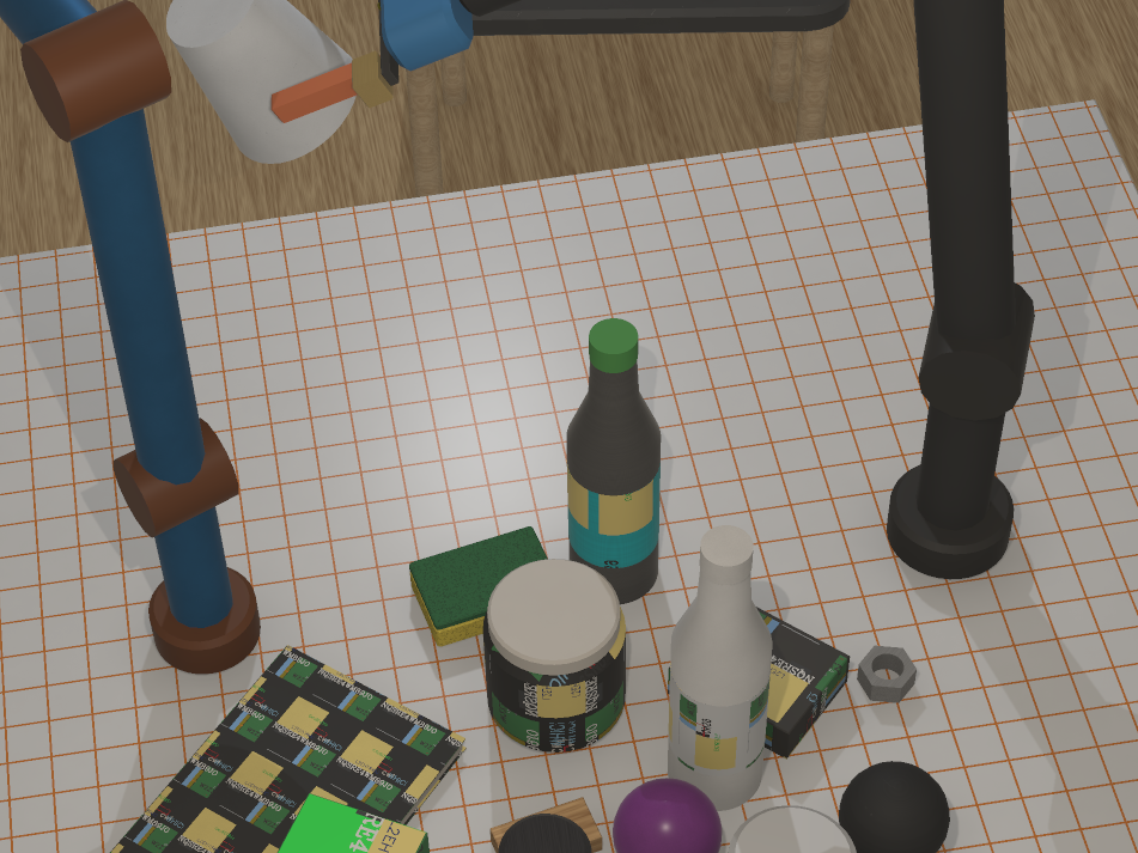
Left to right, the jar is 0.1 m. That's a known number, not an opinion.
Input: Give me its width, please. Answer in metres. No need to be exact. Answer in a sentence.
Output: The stated value is 0.1 m.
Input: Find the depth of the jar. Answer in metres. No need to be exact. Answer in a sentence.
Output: It's 1.8 m away.
